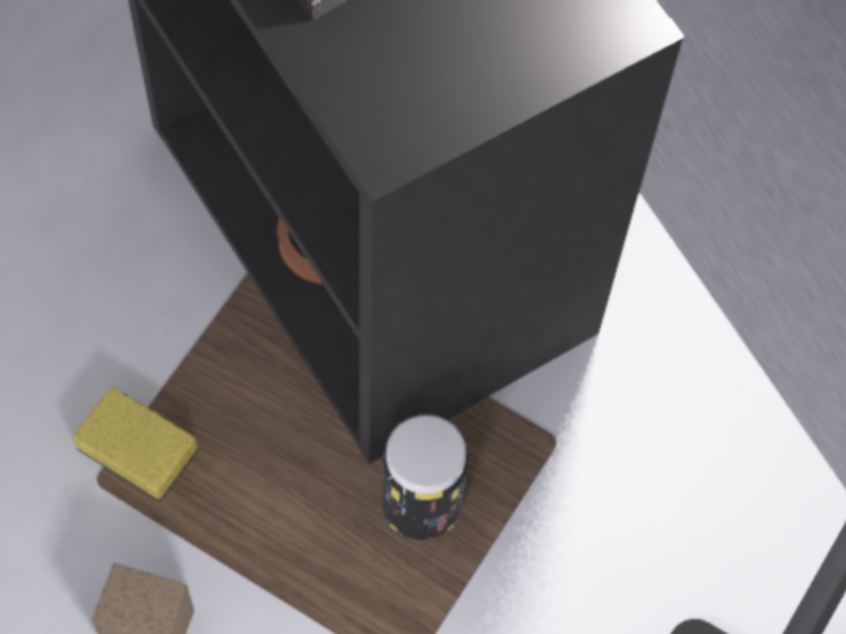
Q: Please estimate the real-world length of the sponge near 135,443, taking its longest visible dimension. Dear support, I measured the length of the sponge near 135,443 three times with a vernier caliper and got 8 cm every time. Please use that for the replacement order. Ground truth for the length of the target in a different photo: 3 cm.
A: 8 cm
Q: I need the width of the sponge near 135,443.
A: 5 cm
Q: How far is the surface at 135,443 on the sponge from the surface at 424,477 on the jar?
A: 23 cm
